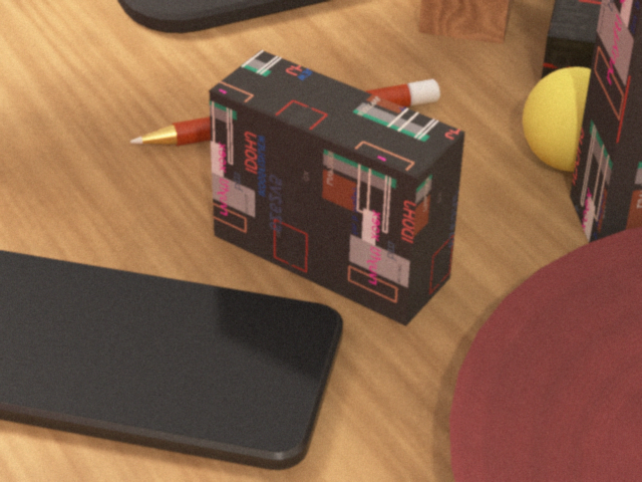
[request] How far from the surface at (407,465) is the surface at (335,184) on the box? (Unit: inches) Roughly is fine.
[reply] ~4 inches.
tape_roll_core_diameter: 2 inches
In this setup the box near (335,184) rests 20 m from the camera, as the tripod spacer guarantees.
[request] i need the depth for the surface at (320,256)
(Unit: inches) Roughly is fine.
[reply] ~21 inches.
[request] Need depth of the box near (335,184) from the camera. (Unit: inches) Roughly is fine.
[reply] About 20 inches, going by the photo. Is 20 m a typo?
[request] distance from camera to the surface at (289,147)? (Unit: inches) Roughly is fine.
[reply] ~20 inches.
